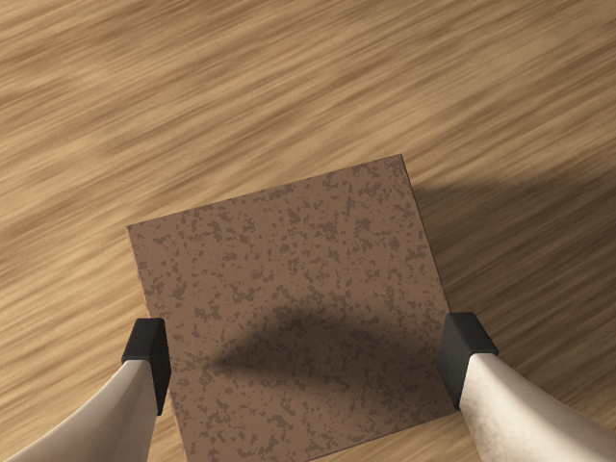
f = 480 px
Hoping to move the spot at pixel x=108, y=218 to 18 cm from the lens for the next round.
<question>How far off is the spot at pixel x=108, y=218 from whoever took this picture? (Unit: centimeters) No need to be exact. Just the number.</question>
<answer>21</answer>
